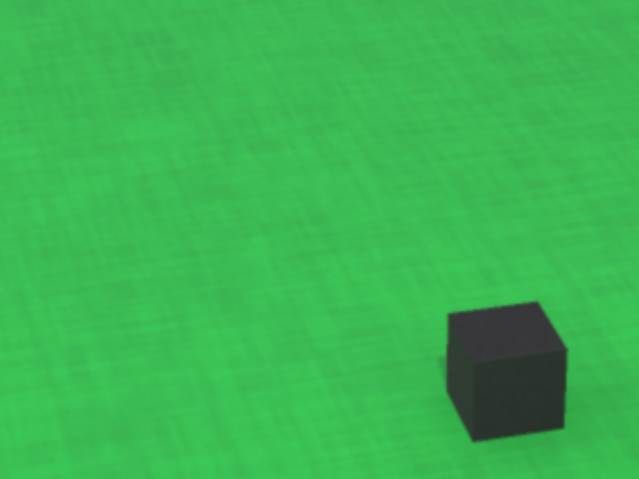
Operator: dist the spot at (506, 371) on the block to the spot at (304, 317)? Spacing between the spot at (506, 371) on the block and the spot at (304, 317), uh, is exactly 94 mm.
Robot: 94 mm.
